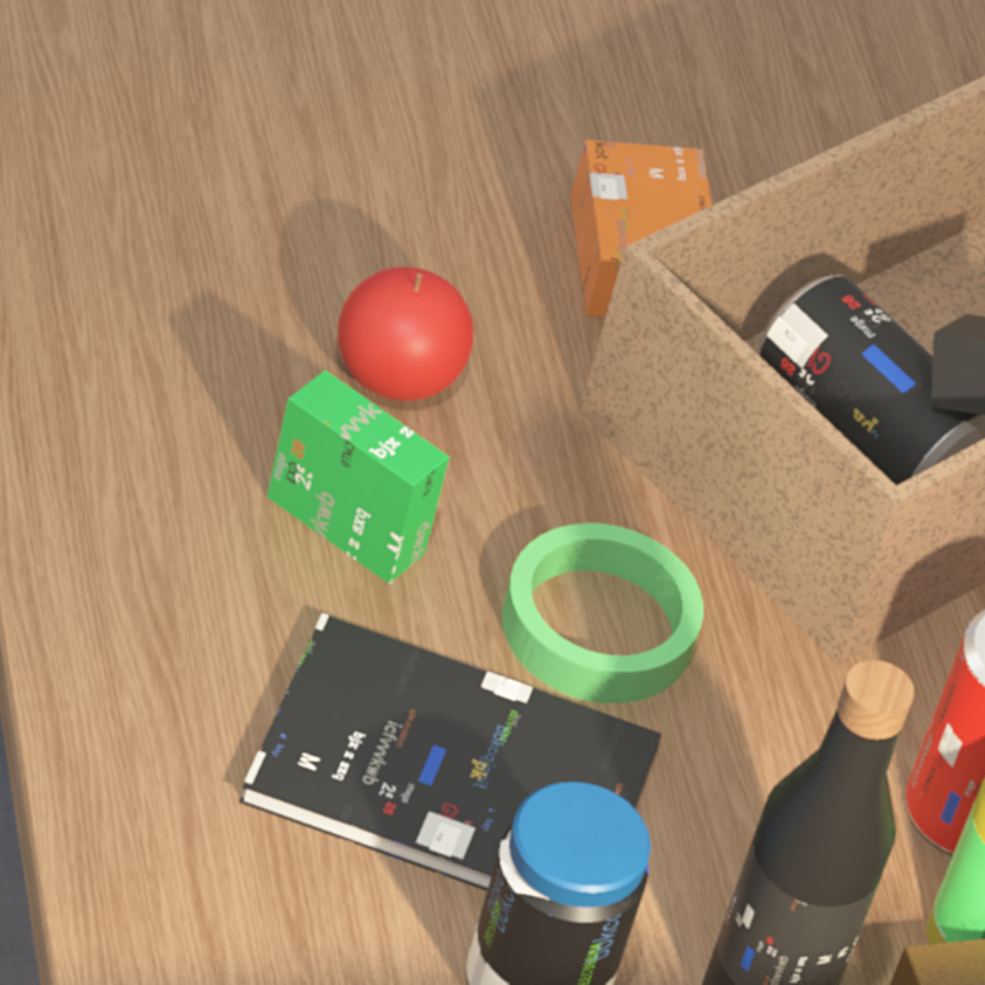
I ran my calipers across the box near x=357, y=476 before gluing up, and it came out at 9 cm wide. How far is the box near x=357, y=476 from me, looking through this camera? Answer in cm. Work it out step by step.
Physical size ≈ 9.0 cm (as stated)
Edges: (282, 424), (430, 528)
Size in the image = √((430 − 282)² + (528 − 424)²) = 181 px
Focal length ≈ 4730 px
Distance from the camera = focal length × physical size ÷ size in the image = 4730 × 9.0 ÷ 181 = 235.2 cm
